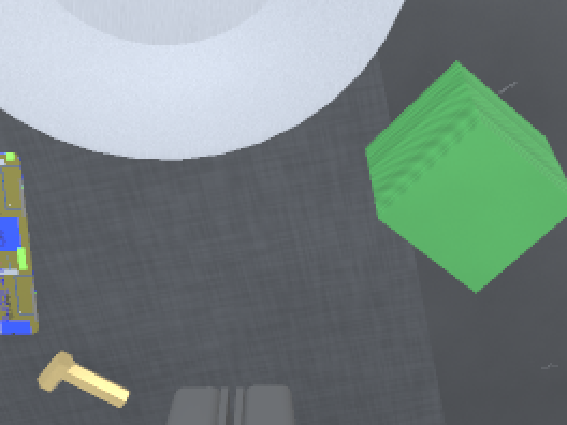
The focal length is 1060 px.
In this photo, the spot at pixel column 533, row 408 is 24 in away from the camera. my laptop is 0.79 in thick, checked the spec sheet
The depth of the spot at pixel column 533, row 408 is 24 in.
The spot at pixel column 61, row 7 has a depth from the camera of 18 in.
